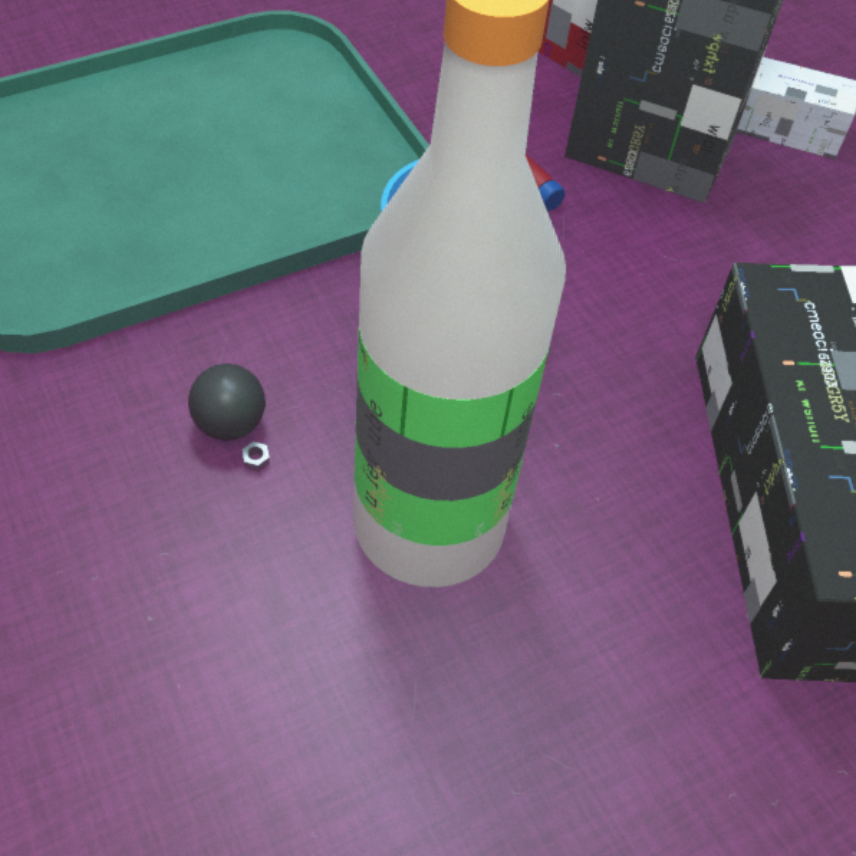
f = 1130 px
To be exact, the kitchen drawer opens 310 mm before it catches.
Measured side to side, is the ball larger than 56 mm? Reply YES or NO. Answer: NO
